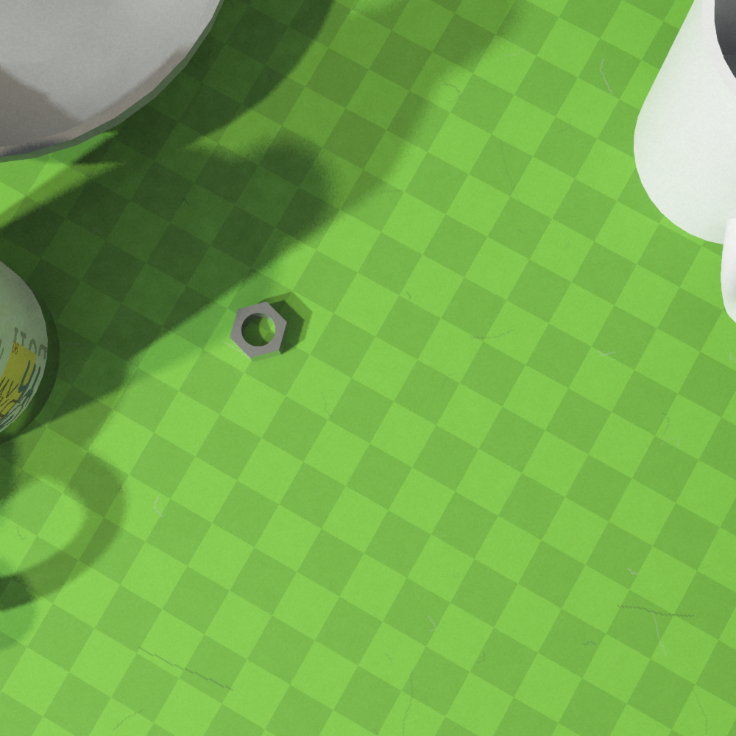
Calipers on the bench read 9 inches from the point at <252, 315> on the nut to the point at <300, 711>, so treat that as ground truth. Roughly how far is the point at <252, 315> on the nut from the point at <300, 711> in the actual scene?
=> 9 inches.
